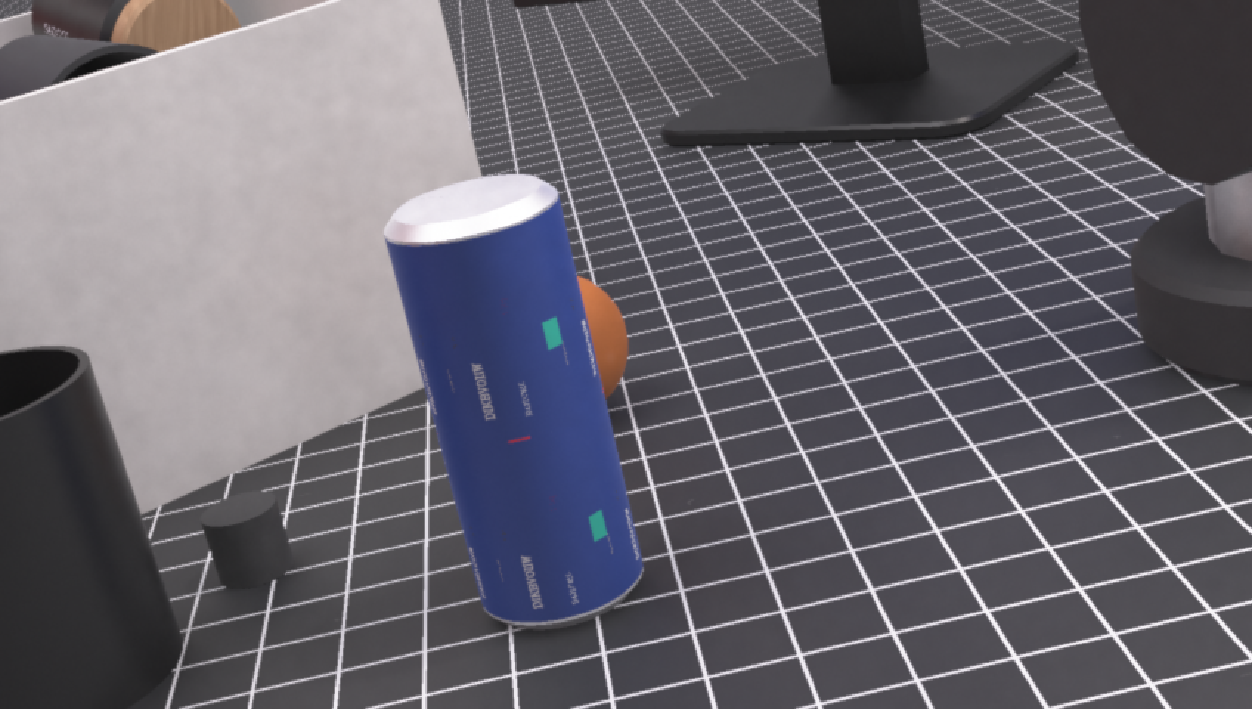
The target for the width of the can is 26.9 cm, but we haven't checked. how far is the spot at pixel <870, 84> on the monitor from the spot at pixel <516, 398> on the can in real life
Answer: Roughly 62.8 cm.
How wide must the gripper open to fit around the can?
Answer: 5.2 cm or so.
